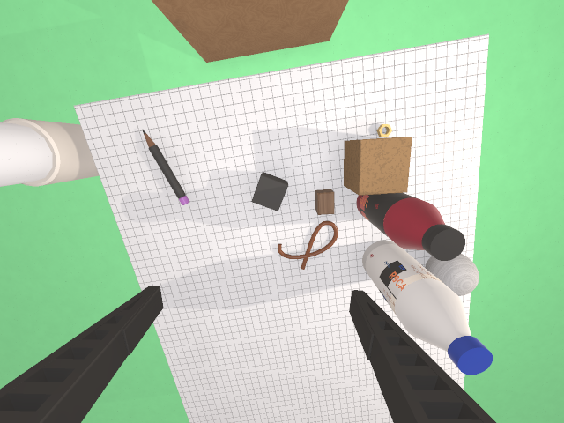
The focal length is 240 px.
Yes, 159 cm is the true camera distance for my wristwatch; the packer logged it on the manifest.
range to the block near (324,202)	33 cm.
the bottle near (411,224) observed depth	23 cm.
